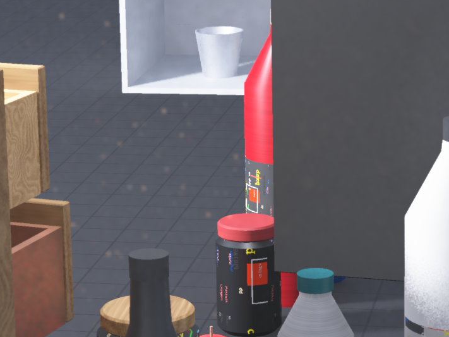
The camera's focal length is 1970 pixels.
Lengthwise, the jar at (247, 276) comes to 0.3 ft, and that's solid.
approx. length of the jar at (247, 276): 0.3 ft
